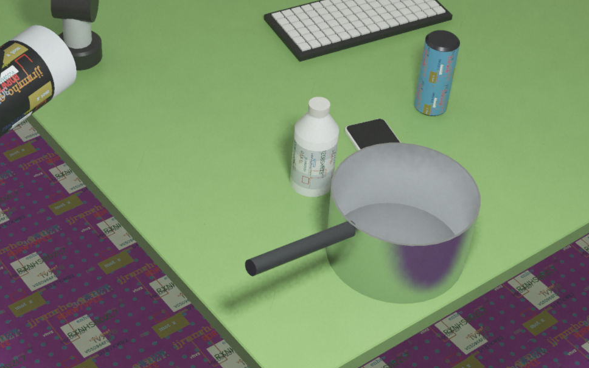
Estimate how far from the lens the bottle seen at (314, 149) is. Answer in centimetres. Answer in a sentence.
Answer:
The bottle seen at (314, 149) sits 169cm from the camera.
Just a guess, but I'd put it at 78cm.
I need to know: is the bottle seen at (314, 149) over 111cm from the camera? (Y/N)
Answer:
Y
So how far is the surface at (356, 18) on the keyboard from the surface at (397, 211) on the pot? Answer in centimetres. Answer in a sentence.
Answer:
The Euclidean distance from the surface at (356, 18) on the keyboard to the surface at (397, 211) on the pot measures 46cm.
